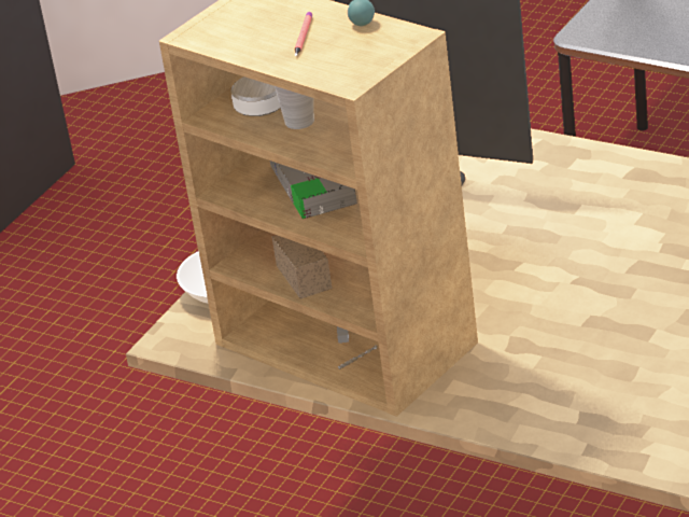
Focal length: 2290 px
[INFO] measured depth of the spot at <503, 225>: 4.12 meters.
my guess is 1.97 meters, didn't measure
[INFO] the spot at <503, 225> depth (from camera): 4.12 meters.
